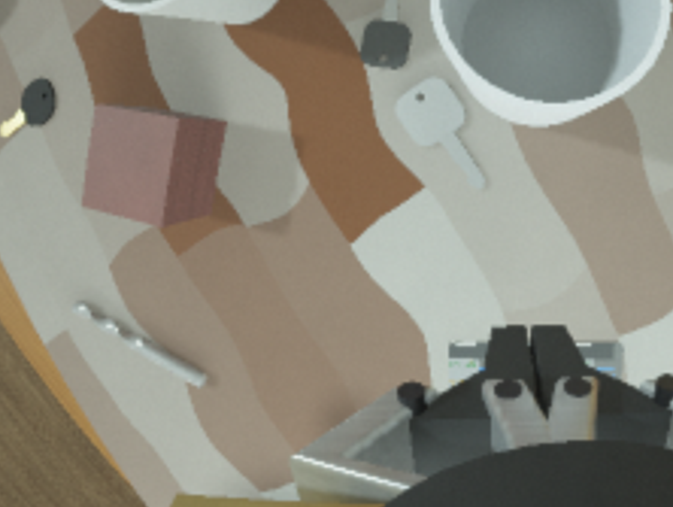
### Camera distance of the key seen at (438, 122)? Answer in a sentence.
In camera coordinates, the key seen at (438, 122) has a depth of 0.264 metres.

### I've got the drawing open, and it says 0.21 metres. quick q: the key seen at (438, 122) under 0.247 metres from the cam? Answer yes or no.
yes

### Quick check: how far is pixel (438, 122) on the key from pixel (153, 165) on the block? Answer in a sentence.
The straight-line distance between pixel (438, 122) on the key and pixel (153, 165) on the block is 0.102 metres.

